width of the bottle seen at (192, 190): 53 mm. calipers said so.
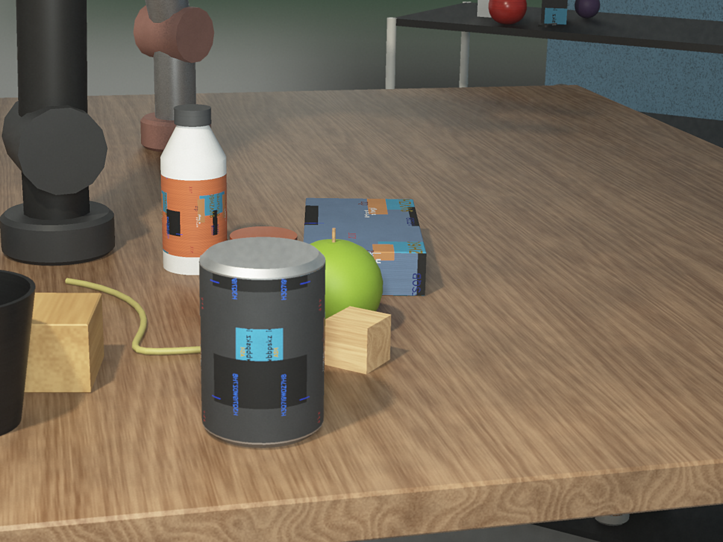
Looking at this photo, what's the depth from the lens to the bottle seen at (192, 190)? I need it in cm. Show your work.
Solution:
Physical size = 5.3 cm (as stated)
Opposite edges: (160, 190), (226, 189)
Size in pixels = sqrt((226 - 160)**2 + (190 - 189)**2) = 66 px
Focal length ~ 1350 px
Distance from the camera = focal length * physical size / size in pixels = 1350 * 5.3 / 66 = 108.4 cm
